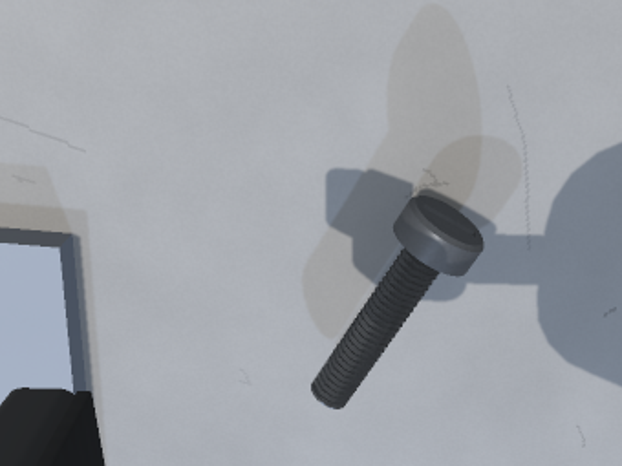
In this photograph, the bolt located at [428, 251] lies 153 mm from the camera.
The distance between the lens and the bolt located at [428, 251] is 153 mm.
